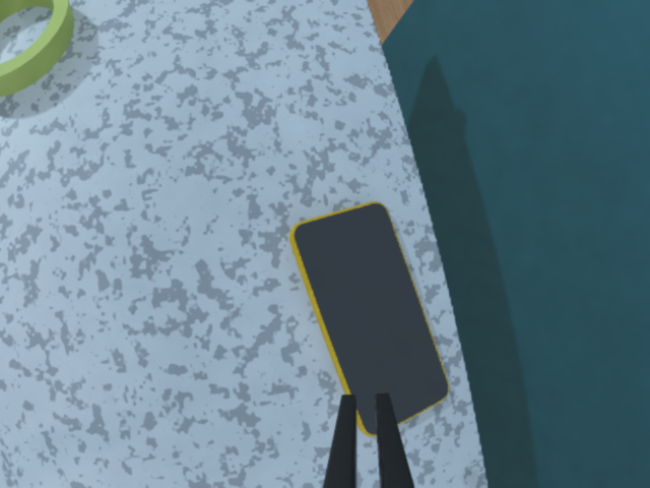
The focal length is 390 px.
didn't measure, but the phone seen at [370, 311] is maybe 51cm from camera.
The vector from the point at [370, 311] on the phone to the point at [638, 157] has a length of 29cm.
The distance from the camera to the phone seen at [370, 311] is 25cm.
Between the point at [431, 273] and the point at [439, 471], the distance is 15cm.
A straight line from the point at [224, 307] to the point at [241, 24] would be 21cm long.
